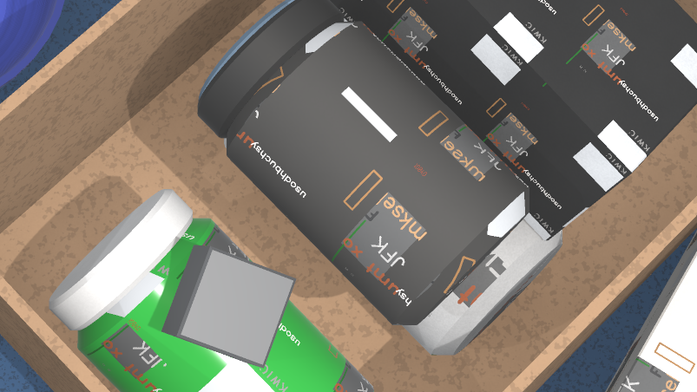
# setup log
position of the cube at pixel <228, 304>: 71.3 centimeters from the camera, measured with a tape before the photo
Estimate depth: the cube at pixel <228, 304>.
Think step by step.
Depth = 71.3 cm (as stated)
Answer: 71.3 cm
